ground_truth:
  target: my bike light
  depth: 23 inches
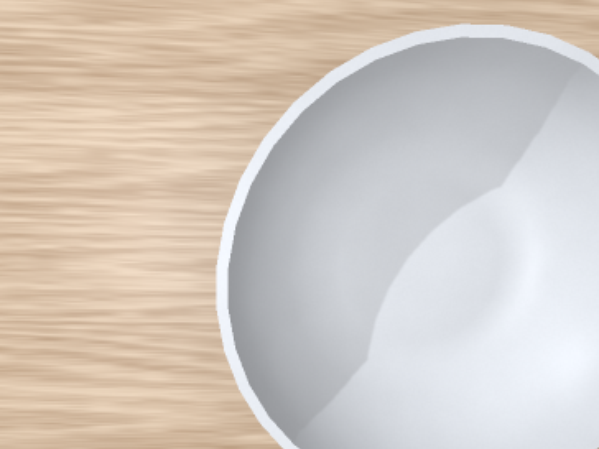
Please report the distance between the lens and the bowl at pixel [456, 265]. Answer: 7.6 inches
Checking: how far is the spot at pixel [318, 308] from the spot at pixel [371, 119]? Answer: 2.3 inches
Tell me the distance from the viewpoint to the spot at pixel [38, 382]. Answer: 7 inches
